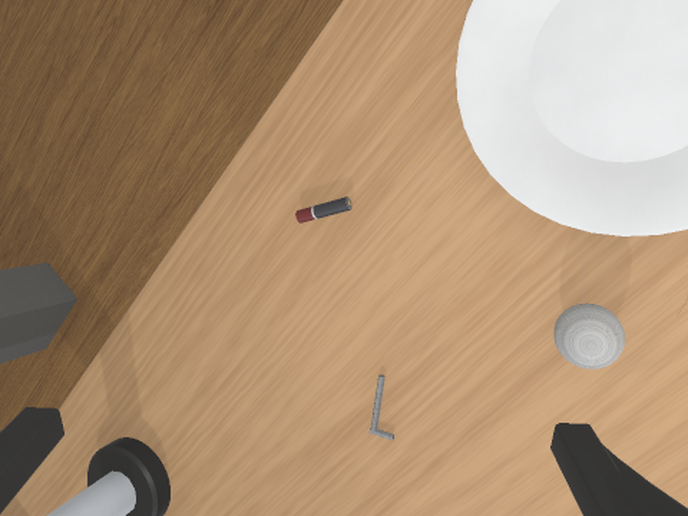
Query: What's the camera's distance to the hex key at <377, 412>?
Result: About 37.6 centimetres
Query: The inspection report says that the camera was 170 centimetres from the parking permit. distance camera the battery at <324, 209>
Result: About 36.2 centimetres
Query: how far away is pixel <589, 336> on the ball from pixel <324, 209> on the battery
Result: About 19.7 centimetres
